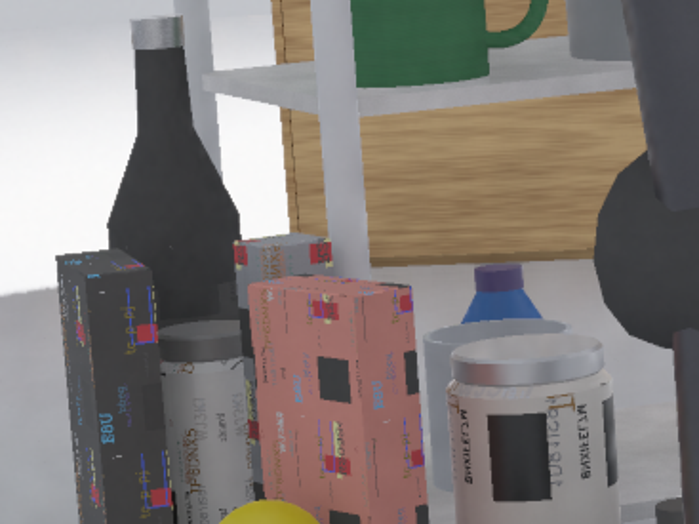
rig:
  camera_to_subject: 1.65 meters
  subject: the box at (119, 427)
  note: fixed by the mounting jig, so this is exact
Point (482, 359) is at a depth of 1.65 meters.
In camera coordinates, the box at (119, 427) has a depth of 1.65 meters.
